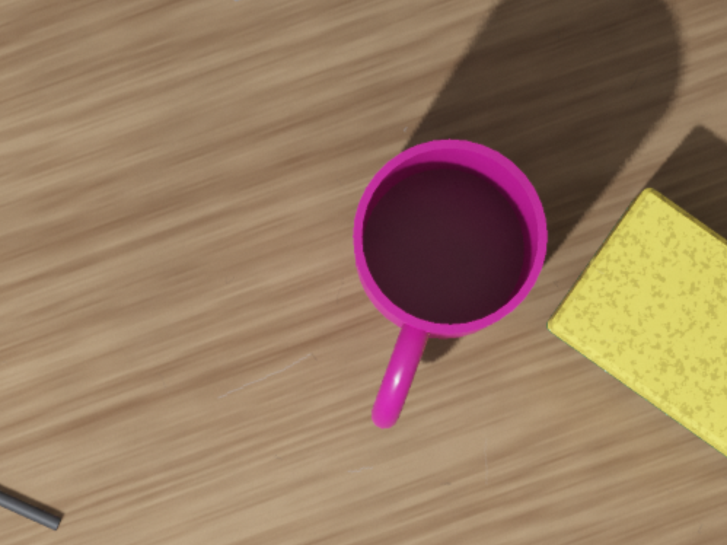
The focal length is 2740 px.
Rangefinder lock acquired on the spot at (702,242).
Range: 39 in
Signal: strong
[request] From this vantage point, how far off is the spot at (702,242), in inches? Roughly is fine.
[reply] 39
